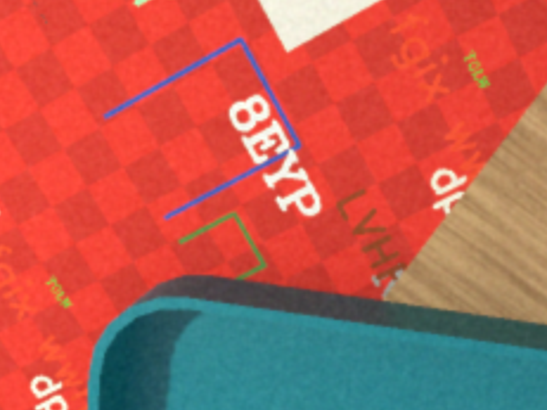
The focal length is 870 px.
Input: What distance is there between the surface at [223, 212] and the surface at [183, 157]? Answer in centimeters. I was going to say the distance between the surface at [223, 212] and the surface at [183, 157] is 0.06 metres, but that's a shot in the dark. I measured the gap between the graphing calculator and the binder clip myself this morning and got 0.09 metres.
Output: 3 centimeters
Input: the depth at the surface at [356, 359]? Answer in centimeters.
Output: 40.3 centimeters
